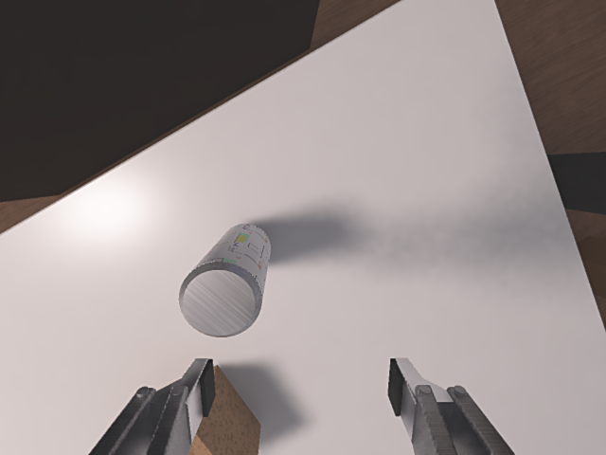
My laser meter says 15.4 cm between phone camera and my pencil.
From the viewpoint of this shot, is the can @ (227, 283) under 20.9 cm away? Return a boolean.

True

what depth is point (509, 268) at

Approx. 33.8 cm.

